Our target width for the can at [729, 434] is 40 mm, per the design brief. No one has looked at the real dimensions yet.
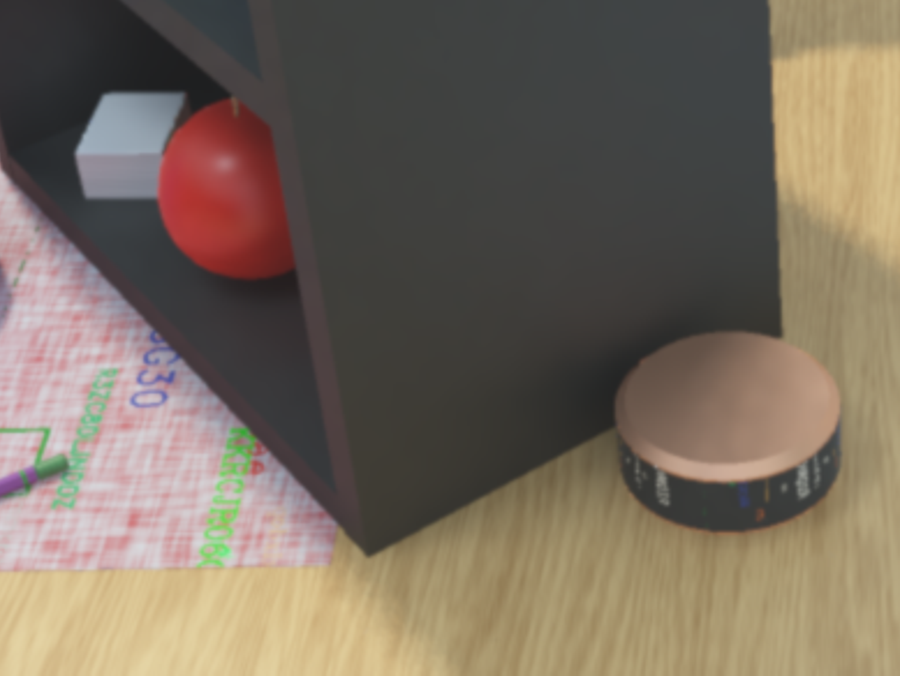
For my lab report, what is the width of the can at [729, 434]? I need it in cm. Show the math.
Depth ≈ 87.0 cm
Opposite edges: (616, 432), (841, 432)
Size in pixels = 841 - 616 = 225 px
Focal length ≈ 2330 px
True size = depth × size in pixels / focal length = 87.0 × 225 / 2330 = 8.4 cm
